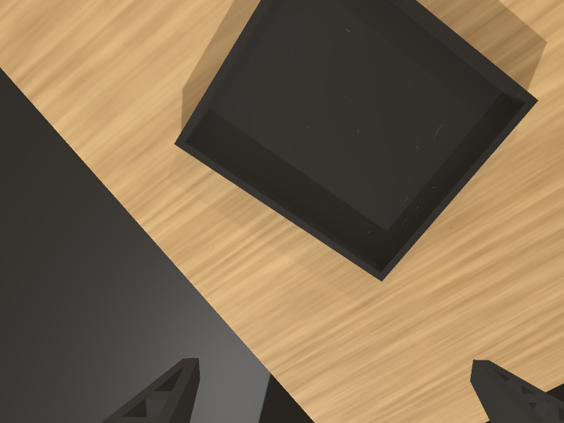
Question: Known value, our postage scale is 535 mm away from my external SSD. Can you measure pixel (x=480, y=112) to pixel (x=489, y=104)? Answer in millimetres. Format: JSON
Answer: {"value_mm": 7}

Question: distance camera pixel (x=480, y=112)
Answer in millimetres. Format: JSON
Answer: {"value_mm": 264}

